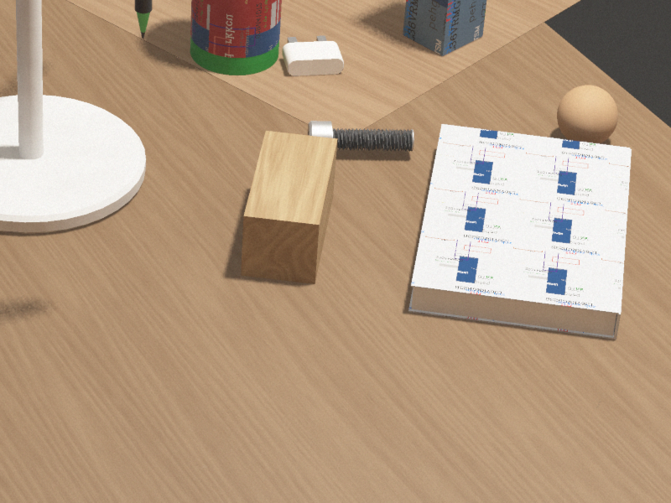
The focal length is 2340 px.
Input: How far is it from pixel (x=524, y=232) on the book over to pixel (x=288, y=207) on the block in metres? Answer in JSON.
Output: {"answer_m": 0.16}
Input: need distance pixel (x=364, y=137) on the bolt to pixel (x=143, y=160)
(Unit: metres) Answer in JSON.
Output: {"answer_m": 0.15}
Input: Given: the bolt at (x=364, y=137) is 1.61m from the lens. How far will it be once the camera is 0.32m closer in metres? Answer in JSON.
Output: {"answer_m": 1.29}
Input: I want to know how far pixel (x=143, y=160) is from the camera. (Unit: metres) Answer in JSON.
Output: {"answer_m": 1.58}
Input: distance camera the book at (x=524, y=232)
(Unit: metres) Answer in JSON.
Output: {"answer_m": 1.52}
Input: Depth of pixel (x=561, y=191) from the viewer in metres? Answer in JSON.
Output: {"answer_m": 1.56}
